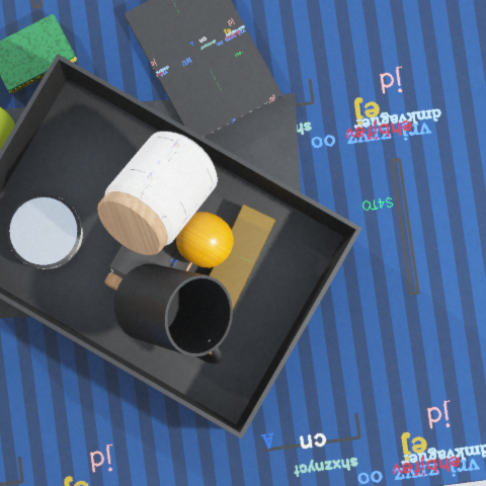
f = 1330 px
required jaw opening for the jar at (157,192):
0.09 m
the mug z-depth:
1.46 m
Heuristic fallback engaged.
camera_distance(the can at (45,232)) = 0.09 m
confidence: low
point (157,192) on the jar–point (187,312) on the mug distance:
0.16 m
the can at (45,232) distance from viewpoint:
1.52 m
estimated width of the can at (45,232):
0.09 m
